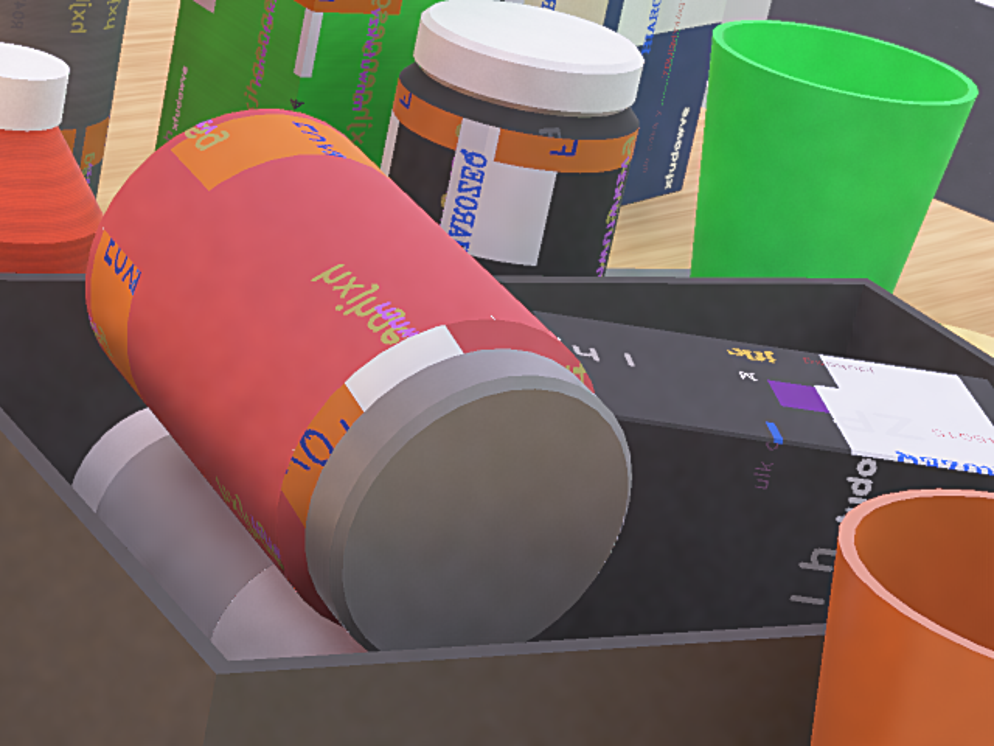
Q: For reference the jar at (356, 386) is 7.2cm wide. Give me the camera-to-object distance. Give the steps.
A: Physical size = 7.2 cm (your figure)
Edges: (232, 509), (477, 264)
Apparent size = √((477 - 232)² + (509 - 264)²) = 346 px
Focal length ≈ 3070 px
Depth = focal length × physical size / apparent size = 3070 × 7.2 / 346 = 63.9 cm
